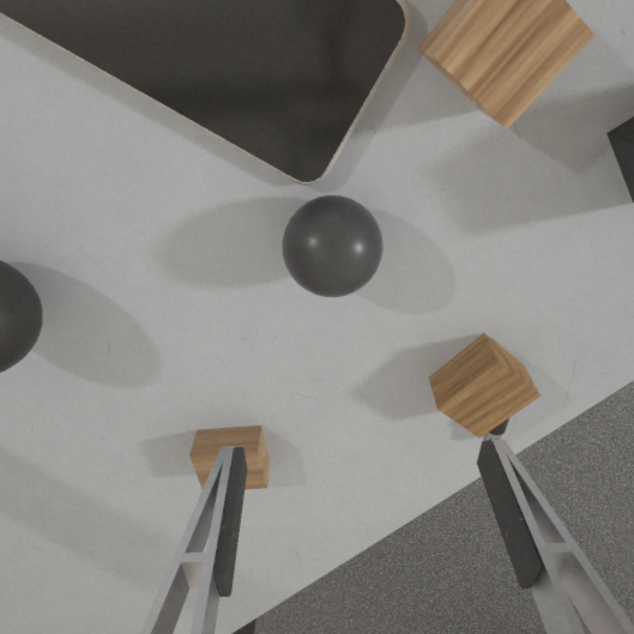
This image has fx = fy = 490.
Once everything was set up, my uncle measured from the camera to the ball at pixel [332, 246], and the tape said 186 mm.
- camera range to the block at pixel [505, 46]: 154 mm
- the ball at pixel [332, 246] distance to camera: 186 mm
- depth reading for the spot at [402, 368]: 269 mm
